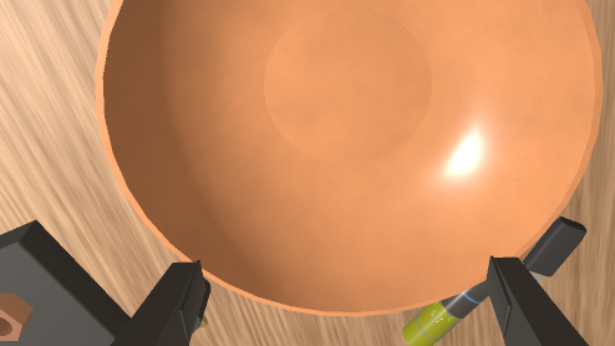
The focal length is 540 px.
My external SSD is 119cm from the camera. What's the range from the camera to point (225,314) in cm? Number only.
35
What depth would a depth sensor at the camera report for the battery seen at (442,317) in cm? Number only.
31
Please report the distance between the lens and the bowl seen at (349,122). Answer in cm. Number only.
27
